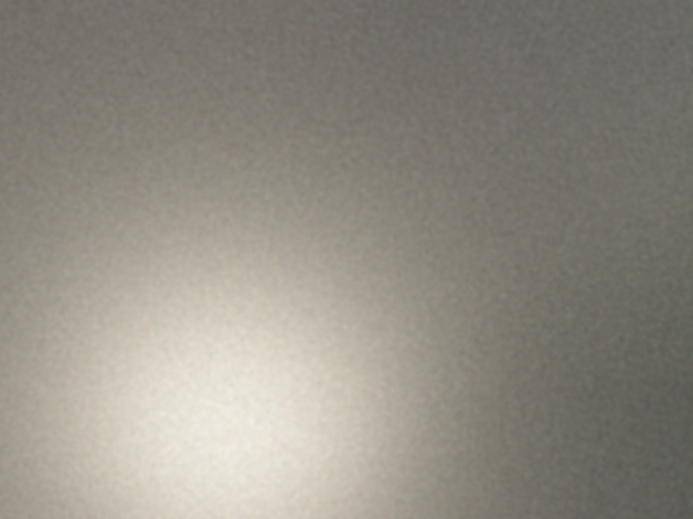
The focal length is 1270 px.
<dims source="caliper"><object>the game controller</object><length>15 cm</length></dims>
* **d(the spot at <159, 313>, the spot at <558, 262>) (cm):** 5
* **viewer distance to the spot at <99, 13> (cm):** 19
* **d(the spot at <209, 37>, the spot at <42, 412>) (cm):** 6
